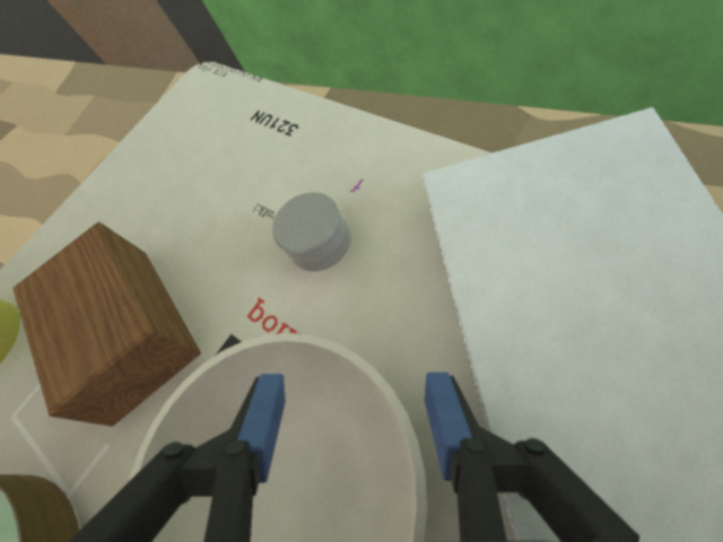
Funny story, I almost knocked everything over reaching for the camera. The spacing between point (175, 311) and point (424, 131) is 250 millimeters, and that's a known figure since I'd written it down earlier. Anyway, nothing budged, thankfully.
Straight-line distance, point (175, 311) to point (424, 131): 250 millimeters.
